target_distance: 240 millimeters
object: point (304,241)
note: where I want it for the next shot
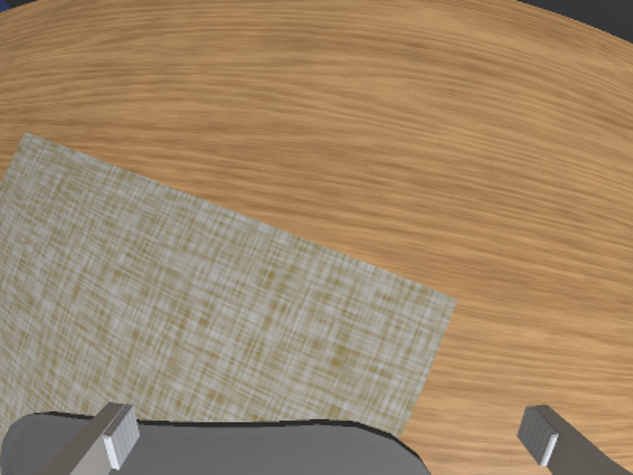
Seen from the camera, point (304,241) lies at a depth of 169 millimeters.
